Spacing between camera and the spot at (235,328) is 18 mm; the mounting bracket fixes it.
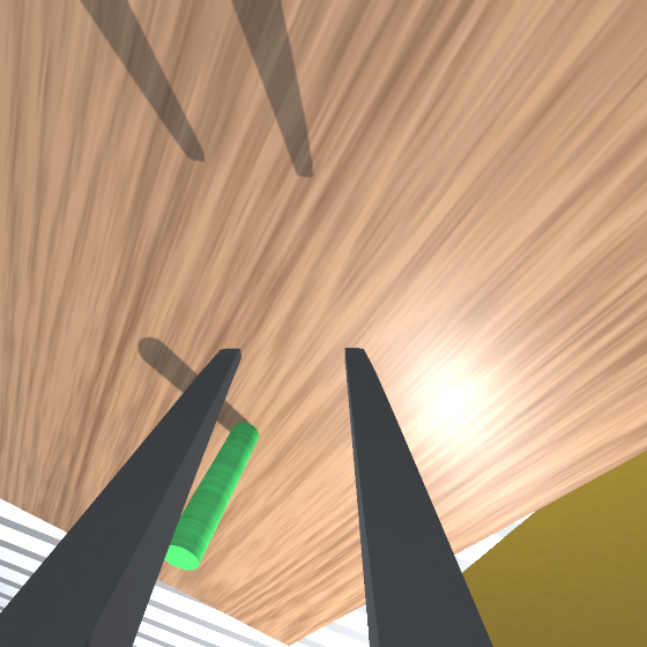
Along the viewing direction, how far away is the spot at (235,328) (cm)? It looks closer to 18 cm, so I'd double-check that 18 mm.
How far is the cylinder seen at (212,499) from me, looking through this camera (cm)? 16.2 cm or so.
